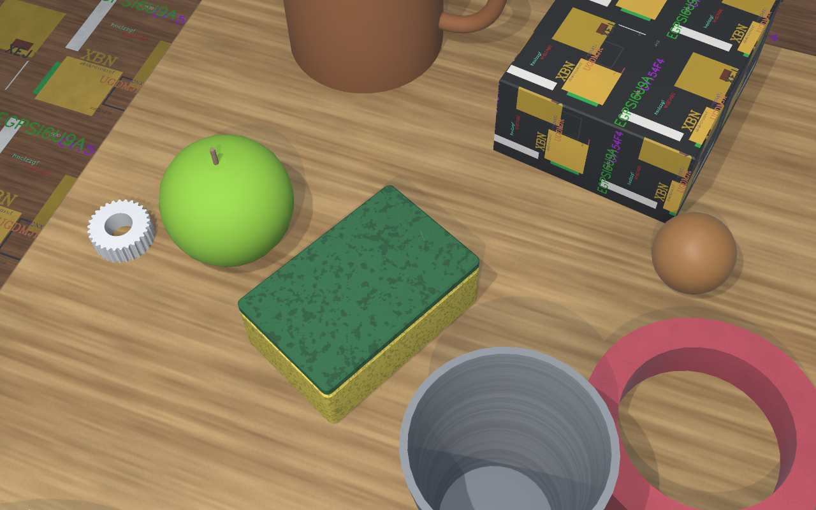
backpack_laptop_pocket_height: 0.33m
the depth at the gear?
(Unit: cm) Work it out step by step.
True span ≈ 3.1 cm
Endpoints: (93, 245), (149, 217)
Span in pixels = √((149 − 93)² + (245 − 217)²) = 63 px
Focal length ≈ 1000 px
Distance = focal length × true span / span in pixels = 1000 × 3.1 / 63 = 49.2 cm
